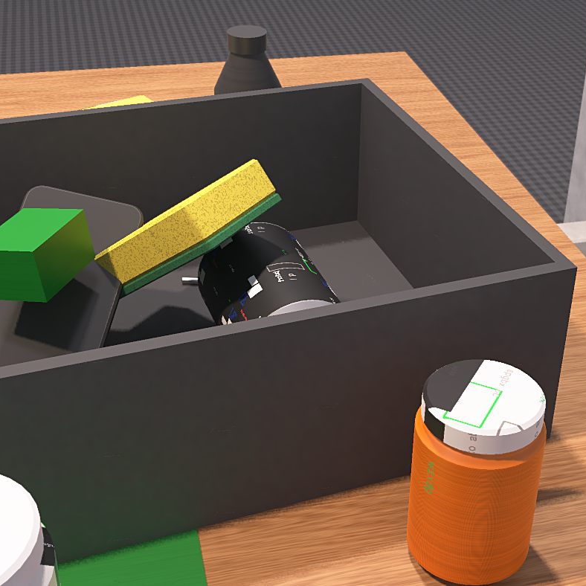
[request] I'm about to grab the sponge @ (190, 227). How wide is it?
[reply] Somewhere near 3.2 cm.
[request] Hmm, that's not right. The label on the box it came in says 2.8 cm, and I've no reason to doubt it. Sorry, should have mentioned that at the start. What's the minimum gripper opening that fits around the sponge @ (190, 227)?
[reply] 2.8 cm wide.
